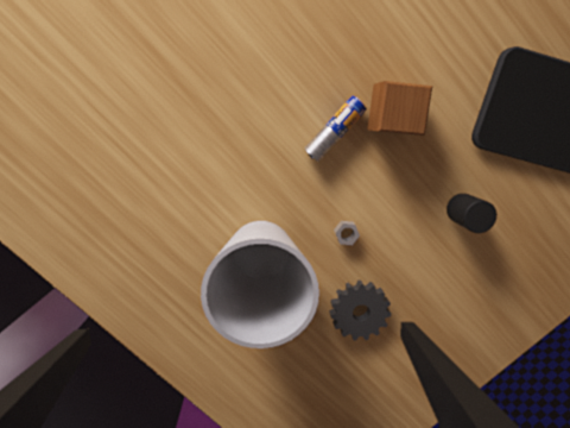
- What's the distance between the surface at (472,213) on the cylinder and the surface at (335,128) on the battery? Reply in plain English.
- In the real scene, the surface at (472,213) on the cylinder and the surface at (335,128) on the battery are separated by 0.111 m, point to point.
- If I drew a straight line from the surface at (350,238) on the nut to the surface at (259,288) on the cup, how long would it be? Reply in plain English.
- Between the surface at (350,238) on the nut and the surface at (259,288) on the cup, the distance is 0.078 m.
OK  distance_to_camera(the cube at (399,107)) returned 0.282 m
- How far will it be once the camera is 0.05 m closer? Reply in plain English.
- That comes to 0.232 m.
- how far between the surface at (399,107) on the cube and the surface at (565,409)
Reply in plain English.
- The direct distance between the surface at (399,107) on the cube and the surface at (565,409) works out to 0.628 m.
